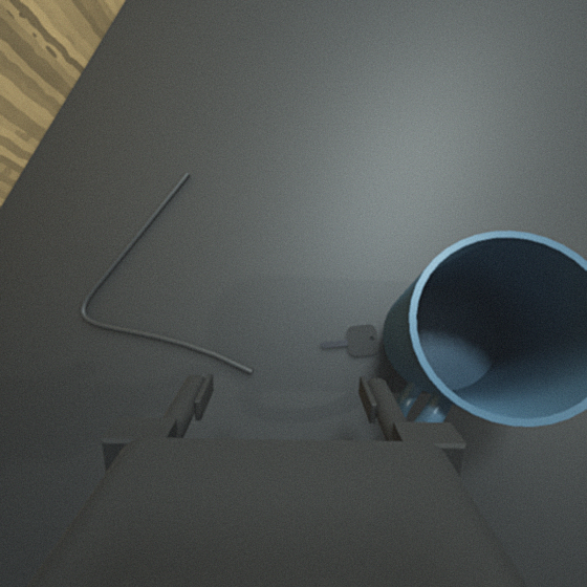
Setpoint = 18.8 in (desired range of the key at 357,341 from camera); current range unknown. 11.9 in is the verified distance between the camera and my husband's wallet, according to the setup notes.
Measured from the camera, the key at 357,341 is 10.1 in away.
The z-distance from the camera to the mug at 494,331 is 9.5 in.
